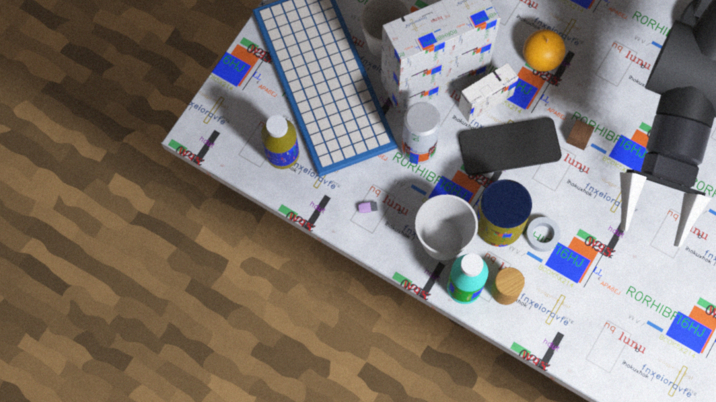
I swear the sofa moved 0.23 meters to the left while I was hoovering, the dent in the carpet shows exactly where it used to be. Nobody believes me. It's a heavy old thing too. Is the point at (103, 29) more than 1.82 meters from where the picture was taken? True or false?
True.
